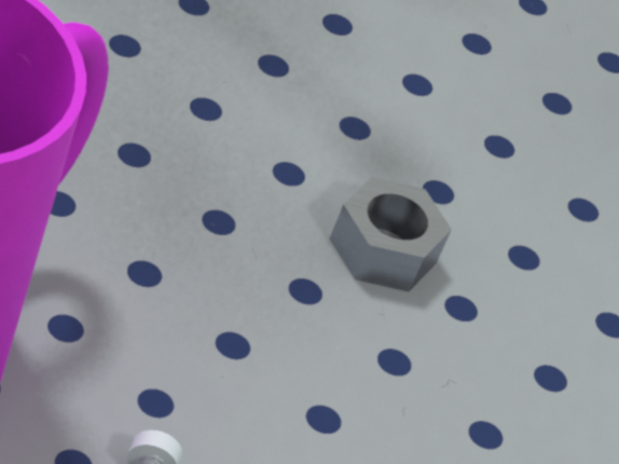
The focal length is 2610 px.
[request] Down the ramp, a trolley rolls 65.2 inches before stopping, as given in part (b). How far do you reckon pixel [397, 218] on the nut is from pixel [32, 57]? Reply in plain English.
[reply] About 6.9 inches apart.
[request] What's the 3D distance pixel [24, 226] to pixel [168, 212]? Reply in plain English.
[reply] About 5.6 inches apart.
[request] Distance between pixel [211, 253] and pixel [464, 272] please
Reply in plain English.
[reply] I get 3.4 inches.
